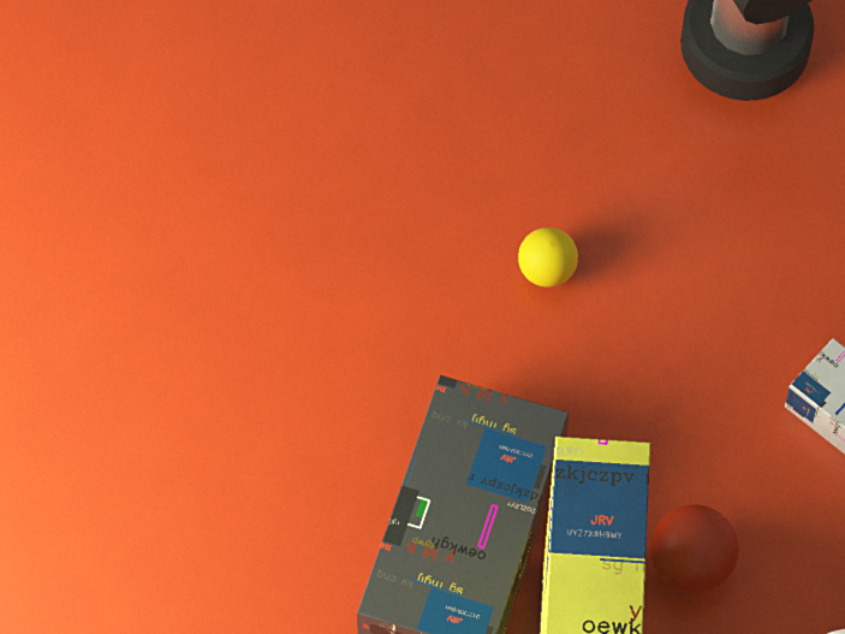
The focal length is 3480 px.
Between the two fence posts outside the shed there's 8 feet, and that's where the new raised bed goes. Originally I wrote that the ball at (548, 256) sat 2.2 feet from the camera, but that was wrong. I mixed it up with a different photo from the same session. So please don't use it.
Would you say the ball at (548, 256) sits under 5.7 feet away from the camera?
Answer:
no
